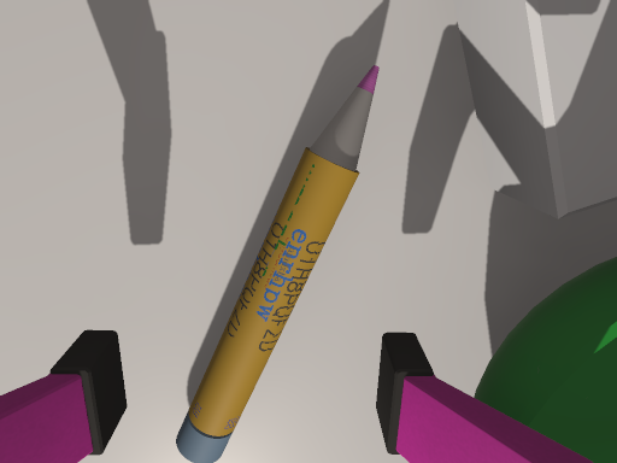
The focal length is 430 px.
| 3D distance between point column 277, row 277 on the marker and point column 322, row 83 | 51 millimetres |
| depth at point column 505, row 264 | 131 millimetres |
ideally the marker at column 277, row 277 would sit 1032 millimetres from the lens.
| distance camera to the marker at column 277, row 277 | 112 millimetres |
